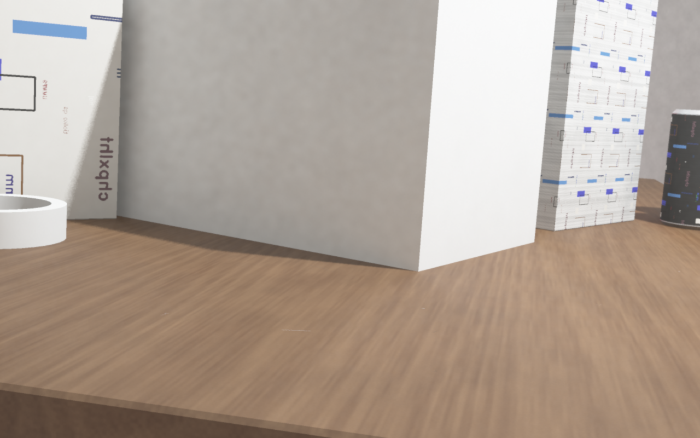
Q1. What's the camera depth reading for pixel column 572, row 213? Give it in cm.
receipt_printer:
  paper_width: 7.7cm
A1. 84

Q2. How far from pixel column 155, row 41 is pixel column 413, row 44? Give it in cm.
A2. 23.8

